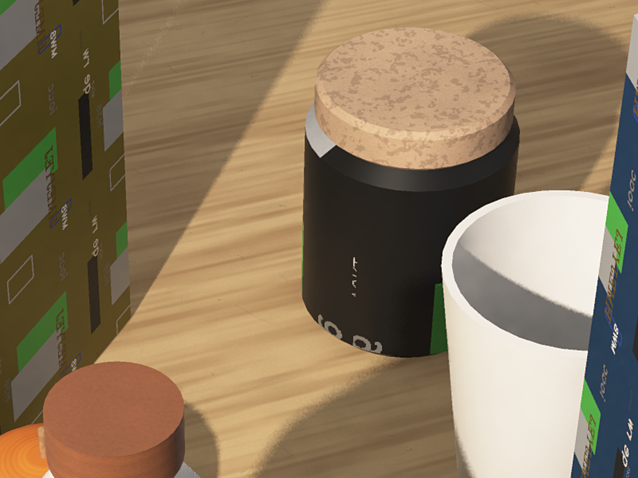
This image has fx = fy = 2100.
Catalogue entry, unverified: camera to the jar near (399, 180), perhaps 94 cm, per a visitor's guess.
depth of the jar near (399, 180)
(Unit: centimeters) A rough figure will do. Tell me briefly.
Roughly 68 cm.
